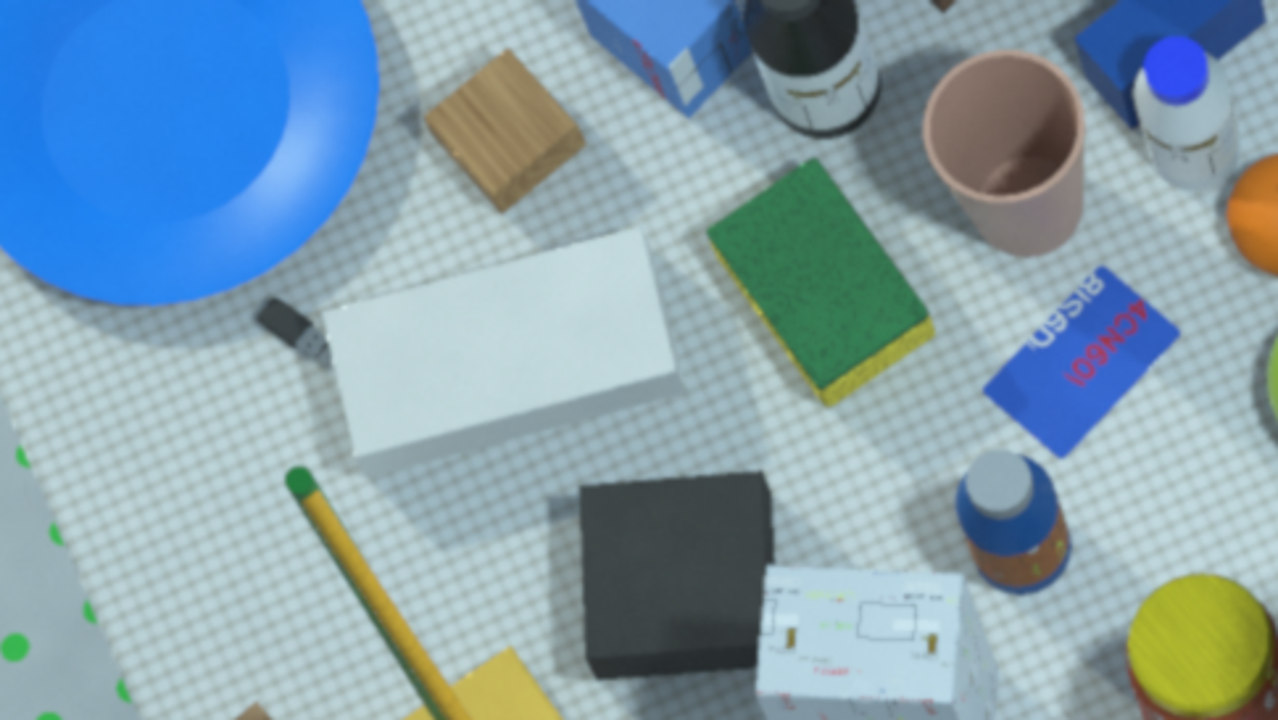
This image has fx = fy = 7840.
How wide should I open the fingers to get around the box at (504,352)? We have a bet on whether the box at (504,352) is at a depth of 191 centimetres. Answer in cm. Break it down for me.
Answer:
Depth ≈ 376.9 cm
Endpoints: (481, 269), (525, 434)
Apparent size = √((525 - 481)² + (434 - 269)²) = 171 px
Physical size = depth × apparent size / focal length = 376.9 × 171 / 7840 = 8.2 cm
